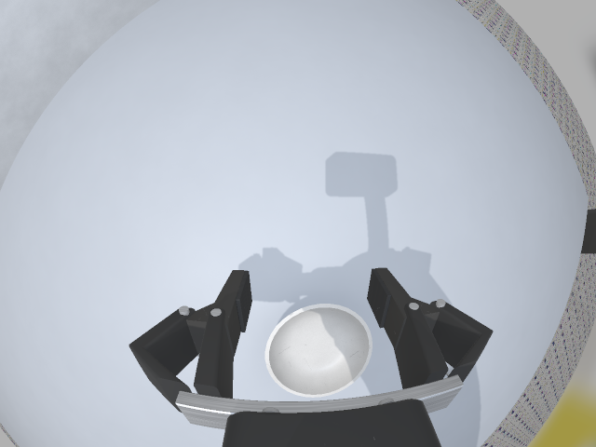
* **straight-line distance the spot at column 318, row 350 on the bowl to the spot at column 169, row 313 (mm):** 130
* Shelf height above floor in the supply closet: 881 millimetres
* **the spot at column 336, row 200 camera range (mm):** 195
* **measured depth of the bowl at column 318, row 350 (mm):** 181
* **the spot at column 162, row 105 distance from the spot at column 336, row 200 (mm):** 185
